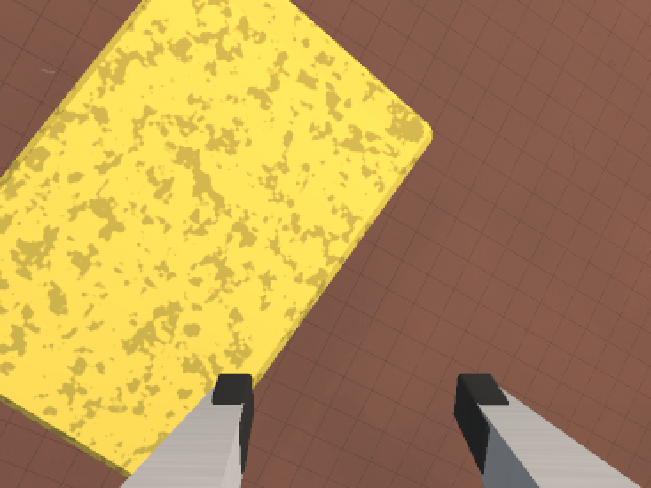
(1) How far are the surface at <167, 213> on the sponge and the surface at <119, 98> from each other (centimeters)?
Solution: ~2.6 cm
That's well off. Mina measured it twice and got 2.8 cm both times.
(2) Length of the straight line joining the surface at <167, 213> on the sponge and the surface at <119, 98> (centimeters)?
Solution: 2.8 cm
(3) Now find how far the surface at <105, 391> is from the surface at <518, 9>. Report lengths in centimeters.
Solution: ~17 cm
